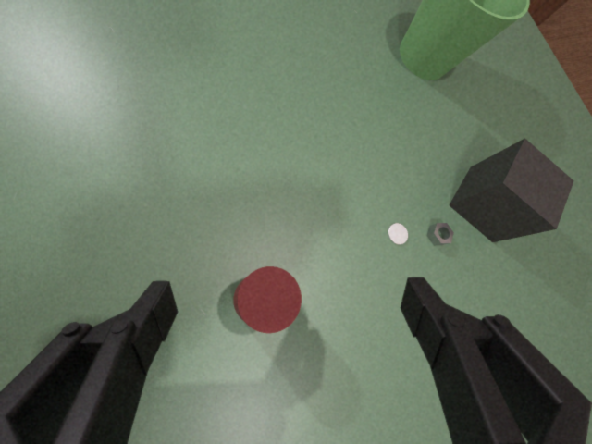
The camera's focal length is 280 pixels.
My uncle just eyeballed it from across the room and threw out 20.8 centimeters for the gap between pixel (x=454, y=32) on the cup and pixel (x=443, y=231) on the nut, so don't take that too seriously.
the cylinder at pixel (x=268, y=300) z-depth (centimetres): 16.5
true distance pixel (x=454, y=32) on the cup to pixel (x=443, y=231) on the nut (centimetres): 18.4
